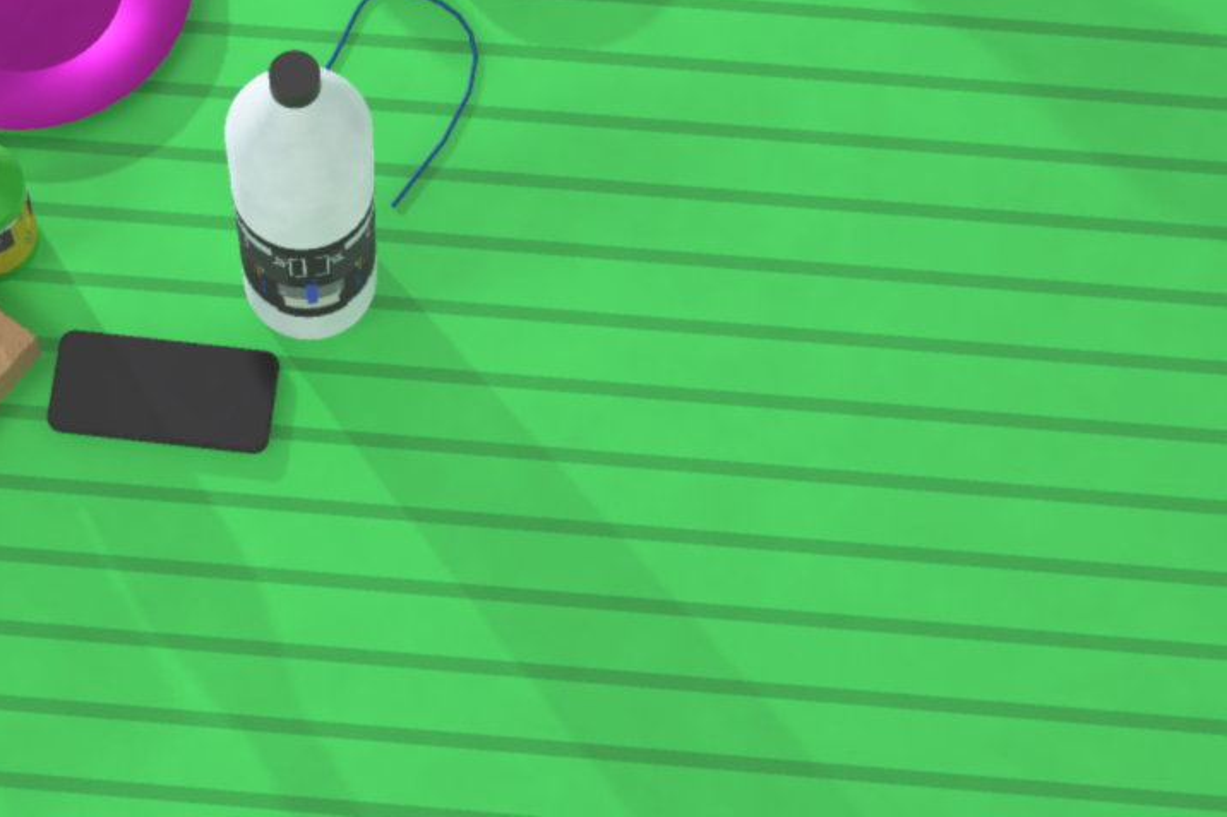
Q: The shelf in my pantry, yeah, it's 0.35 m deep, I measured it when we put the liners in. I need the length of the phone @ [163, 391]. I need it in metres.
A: Around 0.14 m, longest side.
